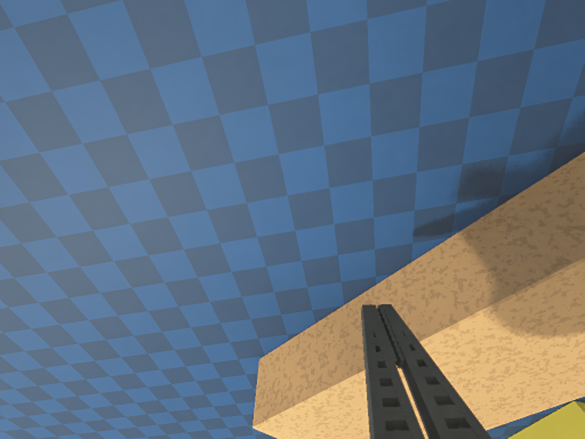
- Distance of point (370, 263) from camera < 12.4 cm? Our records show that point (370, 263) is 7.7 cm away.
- yes
